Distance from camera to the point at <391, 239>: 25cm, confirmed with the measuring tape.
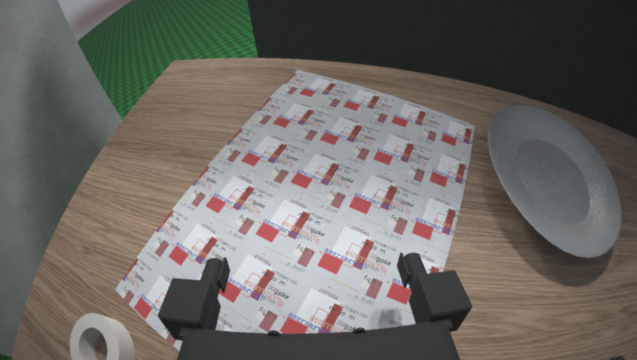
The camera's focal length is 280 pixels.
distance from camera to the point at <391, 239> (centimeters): 25
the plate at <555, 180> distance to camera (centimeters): 27.2
